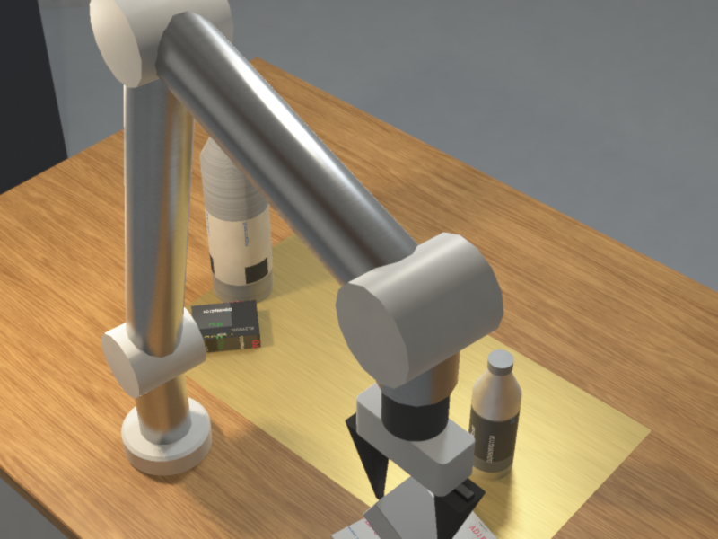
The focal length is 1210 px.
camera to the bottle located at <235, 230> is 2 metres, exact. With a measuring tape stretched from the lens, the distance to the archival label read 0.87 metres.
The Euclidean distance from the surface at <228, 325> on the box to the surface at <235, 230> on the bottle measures 0.16 metres.
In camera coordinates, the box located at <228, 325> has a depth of 2.03 metres.
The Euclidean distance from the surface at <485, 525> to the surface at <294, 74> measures 2.95 metres.
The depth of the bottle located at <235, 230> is 2 metres.
